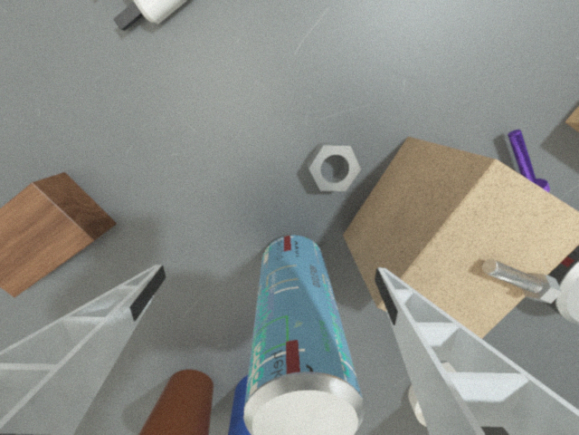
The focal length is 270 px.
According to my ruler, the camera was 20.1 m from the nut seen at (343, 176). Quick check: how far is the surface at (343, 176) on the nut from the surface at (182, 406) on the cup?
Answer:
Around 24.8 centimeters, point to point.
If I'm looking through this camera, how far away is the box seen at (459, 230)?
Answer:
It's about 13.2 centimeters away.
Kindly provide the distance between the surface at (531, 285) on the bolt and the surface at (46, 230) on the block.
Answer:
roughly 29.3 centimeters
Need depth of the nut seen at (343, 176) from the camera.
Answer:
Roughly 20.1 centimeters. The 20.1 m figure must have the wrong number or unit.
